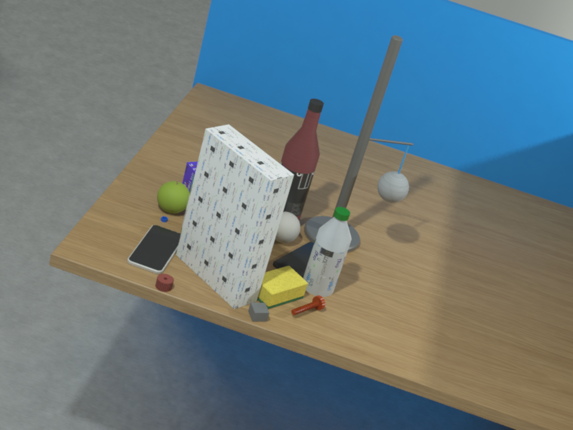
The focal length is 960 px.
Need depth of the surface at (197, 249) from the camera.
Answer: 1.87 metres
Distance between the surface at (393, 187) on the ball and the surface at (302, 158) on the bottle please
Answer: 0.2 metres
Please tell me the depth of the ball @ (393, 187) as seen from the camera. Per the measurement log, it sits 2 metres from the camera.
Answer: 2 metres
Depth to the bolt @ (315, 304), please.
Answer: 1.87 metres
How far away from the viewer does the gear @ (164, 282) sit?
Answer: 1.8 metres
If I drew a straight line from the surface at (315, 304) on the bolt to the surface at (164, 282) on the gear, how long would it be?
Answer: 0.3 metres
